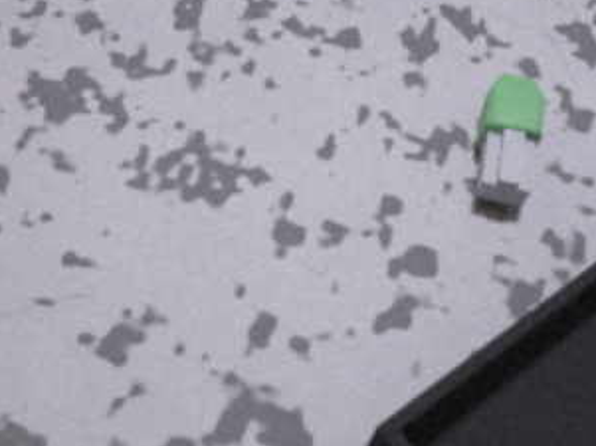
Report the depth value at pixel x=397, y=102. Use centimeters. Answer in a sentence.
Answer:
The scene depth at pixel x=397, y=102 is 17.6 cm.
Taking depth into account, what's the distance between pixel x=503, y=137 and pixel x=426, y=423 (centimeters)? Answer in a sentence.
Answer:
From pixel x=503, y=137 to pixel x=426, y=423 it is 6.9 cm.
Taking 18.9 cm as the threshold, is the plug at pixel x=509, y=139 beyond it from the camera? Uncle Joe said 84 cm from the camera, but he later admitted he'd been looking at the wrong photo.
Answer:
No.
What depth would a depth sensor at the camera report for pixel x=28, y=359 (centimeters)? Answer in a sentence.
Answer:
Seen from the camera, pixel x=28, y=359 lies at a depth of 14.3 cm.
